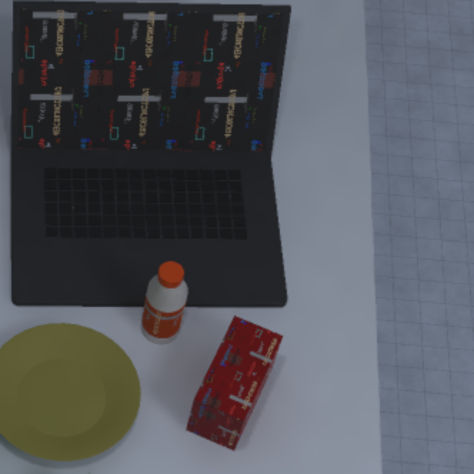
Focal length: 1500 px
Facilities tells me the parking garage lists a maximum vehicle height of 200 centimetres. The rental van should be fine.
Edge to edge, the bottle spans 5 centimetres.
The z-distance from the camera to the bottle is 180 centimetres.
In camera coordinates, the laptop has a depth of 201 centimetres.
